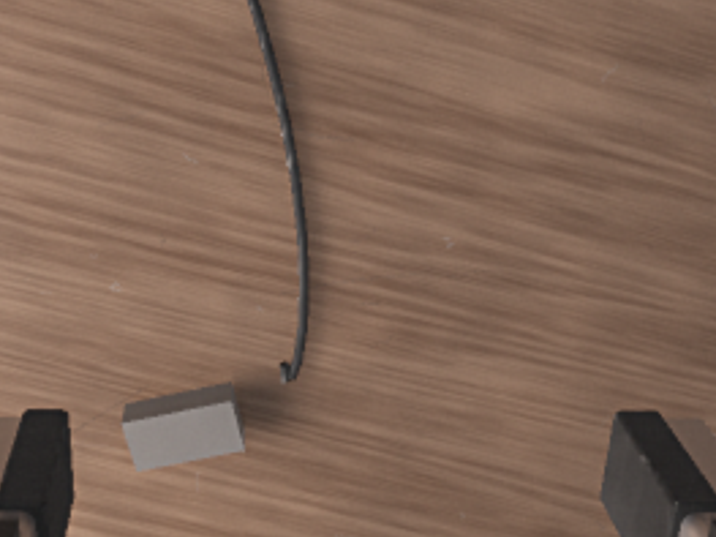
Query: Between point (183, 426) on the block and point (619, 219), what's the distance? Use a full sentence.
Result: Measured in 3D, the distance from point (183, 426) on the block to point (619, 219) is 171 mm.
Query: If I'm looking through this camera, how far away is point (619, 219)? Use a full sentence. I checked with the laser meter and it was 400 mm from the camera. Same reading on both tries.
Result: Point (619, 219) sits 400 mm from the camera.
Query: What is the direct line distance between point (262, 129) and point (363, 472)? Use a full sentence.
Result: From point (262, 129) to point (363, 472) it is 143 mm.
